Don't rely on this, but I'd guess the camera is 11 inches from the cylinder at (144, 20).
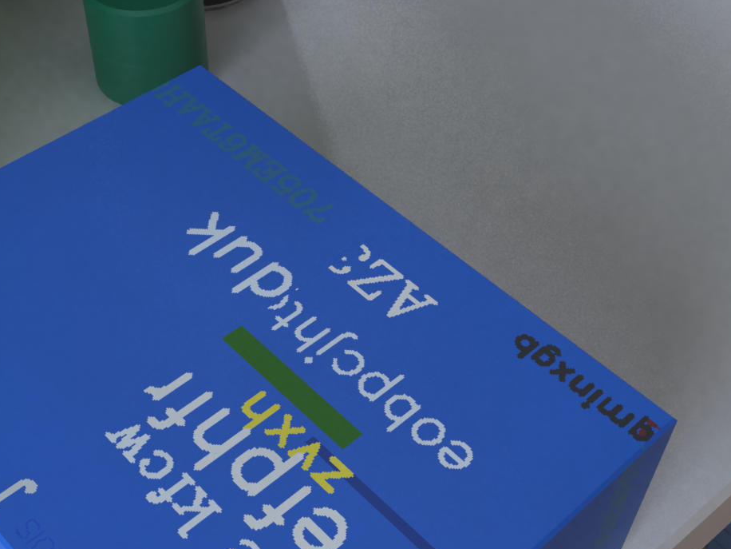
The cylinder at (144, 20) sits 12.7 inches from the camera.
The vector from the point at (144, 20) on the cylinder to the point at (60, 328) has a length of 5.2 inches.
